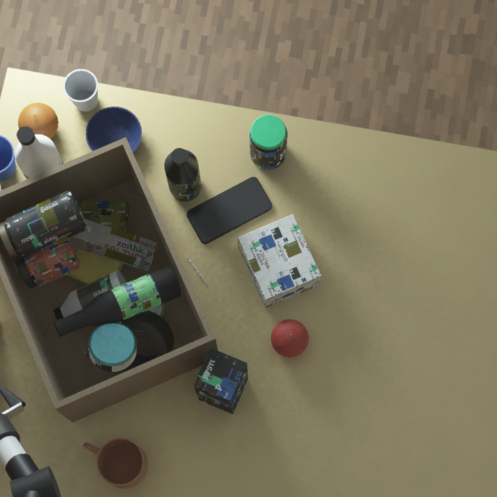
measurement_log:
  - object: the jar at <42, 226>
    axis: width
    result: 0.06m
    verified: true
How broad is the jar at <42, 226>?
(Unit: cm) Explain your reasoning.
Physical size: about 6.0 cm (your figure)
Answer: 6.0 cm
